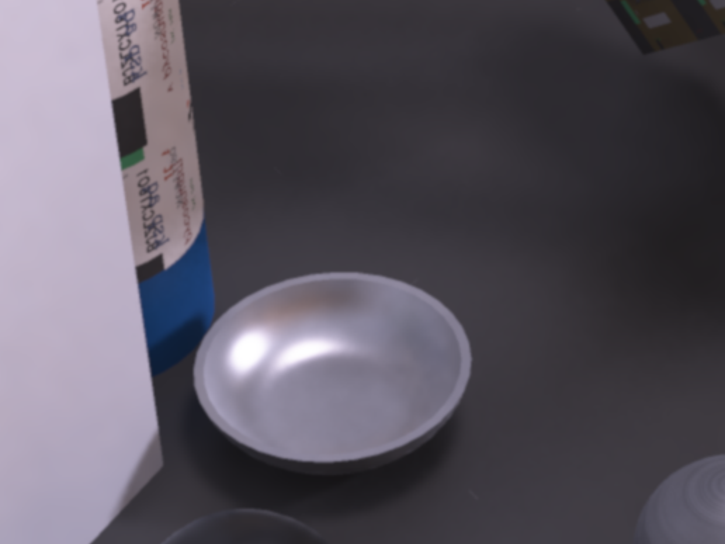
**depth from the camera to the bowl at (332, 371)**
99.8 centimetres

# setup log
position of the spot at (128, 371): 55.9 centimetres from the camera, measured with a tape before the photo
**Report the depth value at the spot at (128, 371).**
55.9 centimetres

